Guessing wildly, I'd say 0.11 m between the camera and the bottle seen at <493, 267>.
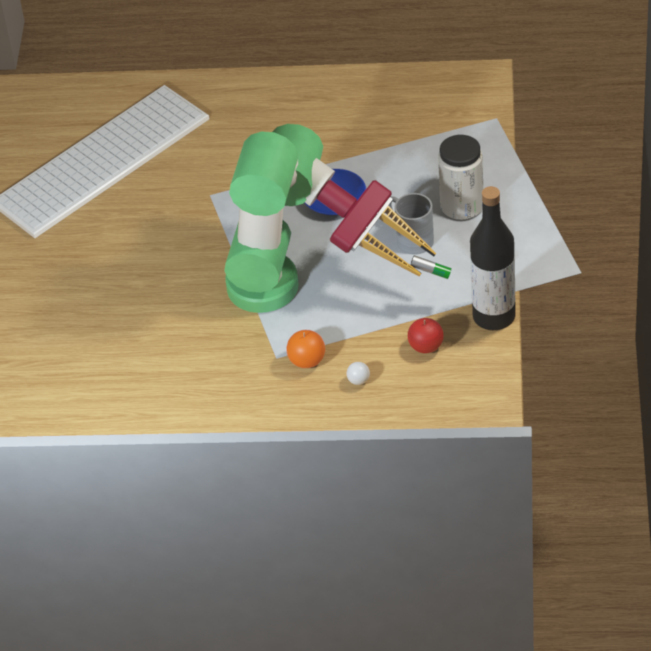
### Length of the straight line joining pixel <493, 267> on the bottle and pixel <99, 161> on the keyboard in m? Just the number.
0.87

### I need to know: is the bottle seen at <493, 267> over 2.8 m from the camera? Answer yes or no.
yes

